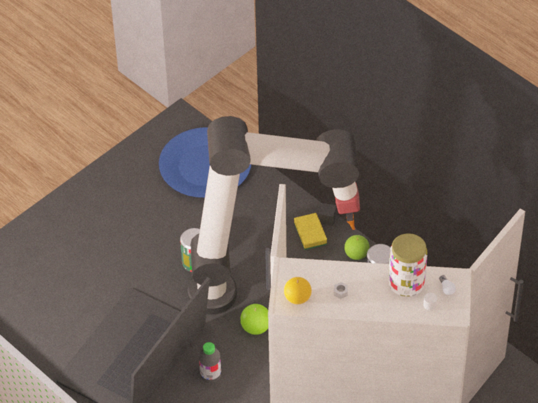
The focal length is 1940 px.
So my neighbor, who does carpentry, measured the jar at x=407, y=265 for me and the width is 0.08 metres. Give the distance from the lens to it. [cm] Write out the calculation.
Actual size = 8.0 cm, as given
Opposite edges: (389, 264), (425, 266)
Size in pixels = √((425 - 389)² + (266 - 264)²) = 36 px
Depth = focal length · actual size / size in pixels = 1940 · 8.0 / 36 = 431.1 cm
